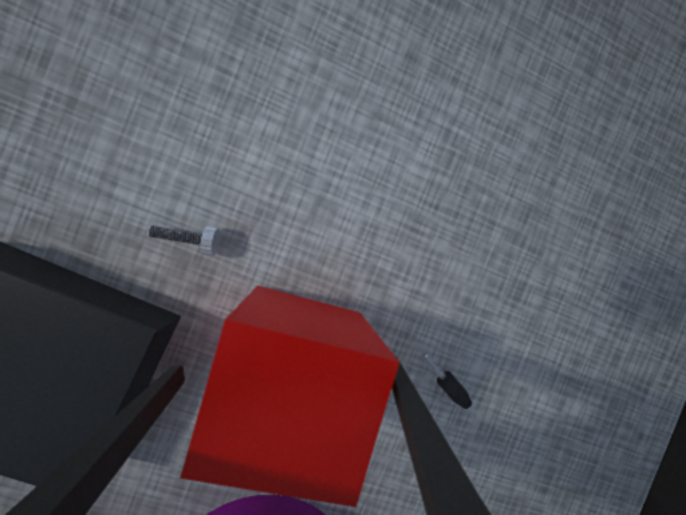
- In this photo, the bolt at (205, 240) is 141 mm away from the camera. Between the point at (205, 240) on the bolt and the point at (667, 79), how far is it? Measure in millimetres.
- 281 mm
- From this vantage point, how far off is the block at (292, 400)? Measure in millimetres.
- 96 mm
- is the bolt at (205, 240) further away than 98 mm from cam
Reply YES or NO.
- YES
